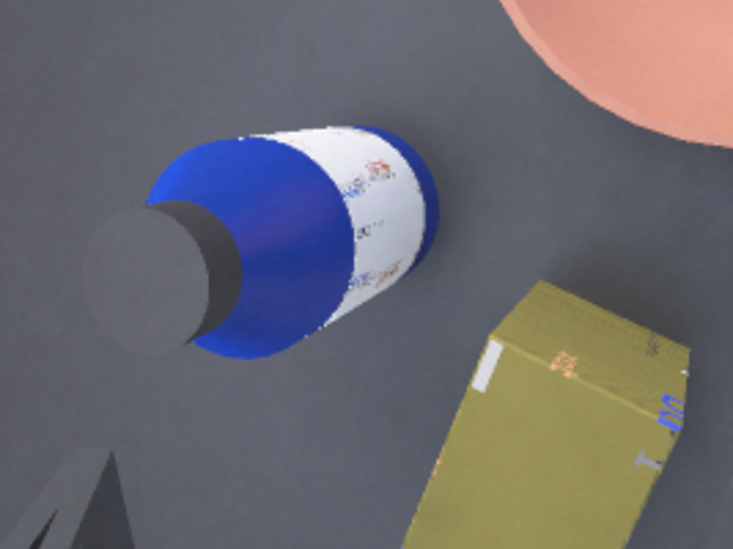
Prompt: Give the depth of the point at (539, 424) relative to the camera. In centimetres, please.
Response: Approx. 21.3 centimeters.

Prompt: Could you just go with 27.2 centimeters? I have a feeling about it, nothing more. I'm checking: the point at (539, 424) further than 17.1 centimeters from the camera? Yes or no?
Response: Yes.

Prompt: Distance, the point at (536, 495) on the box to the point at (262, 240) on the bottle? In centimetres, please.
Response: Approx. 8.9 centimeters.

